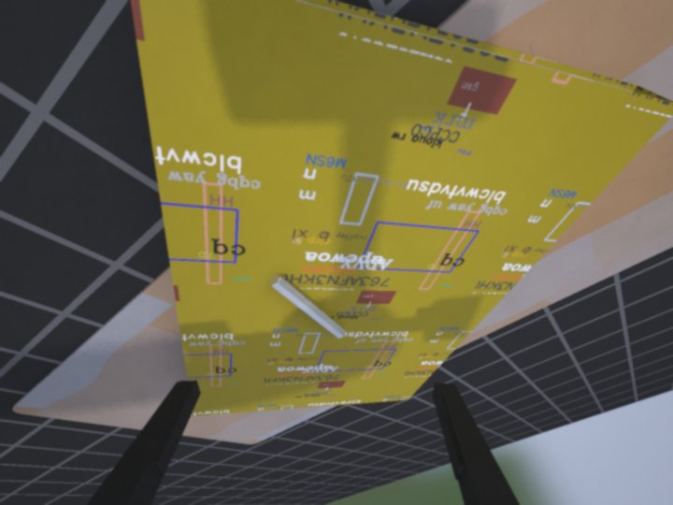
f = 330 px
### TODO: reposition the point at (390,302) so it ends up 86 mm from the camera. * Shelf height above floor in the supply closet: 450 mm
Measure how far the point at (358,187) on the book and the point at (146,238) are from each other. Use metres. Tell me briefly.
Close to 0.093 meters.

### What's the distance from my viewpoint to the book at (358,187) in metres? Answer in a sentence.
The camera is 0.113 meters from the book at (358,187).

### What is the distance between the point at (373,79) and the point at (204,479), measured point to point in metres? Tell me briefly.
Just about 0.507 meters.

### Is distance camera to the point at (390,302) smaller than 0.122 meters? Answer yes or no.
no

